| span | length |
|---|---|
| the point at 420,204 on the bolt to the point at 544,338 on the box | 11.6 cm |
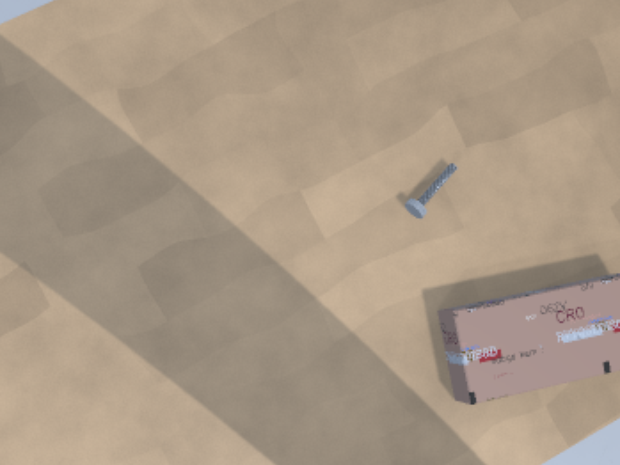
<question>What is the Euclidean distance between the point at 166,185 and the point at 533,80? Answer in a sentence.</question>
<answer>I get 26 cm.</answer>
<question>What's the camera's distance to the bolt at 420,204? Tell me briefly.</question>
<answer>47.5 cm from the camera.</answer>
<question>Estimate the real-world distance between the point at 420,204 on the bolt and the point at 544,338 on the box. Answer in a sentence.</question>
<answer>I get 11.6 cm.</answer>
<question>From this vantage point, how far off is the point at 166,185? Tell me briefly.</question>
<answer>Depth: 45.2 cm.</answer>
